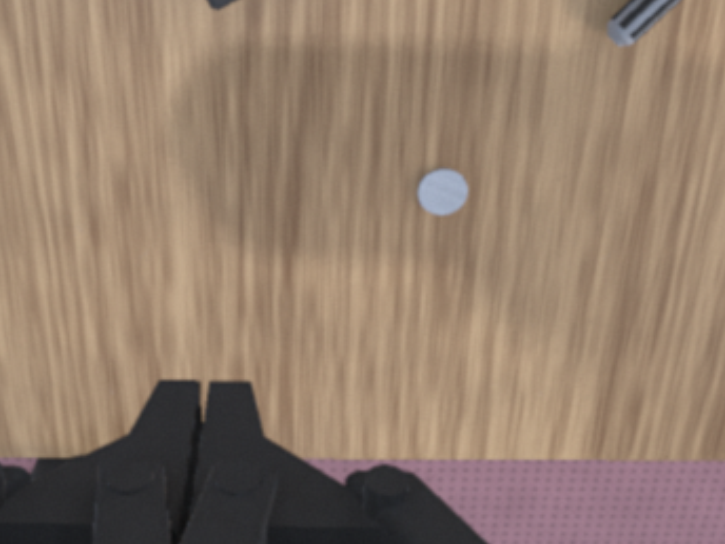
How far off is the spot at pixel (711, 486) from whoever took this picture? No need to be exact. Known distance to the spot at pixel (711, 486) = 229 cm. 229 cm
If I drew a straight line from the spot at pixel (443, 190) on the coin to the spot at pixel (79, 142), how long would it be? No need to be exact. 20 cm
